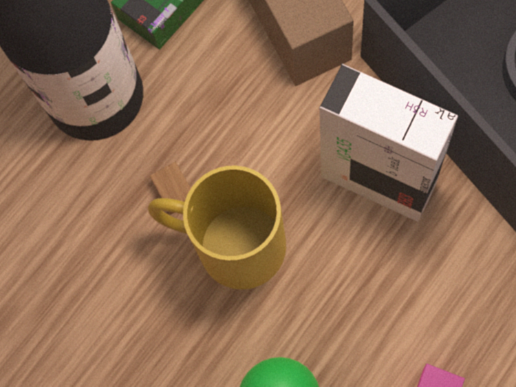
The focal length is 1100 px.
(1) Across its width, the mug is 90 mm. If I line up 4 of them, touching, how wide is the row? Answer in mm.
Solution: 360 mm.
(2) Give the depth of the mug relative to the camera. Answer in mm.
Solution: About 1101 mm.
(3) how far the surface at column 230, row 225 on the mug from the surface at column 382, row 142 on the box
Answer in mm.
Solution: About 236 mm.
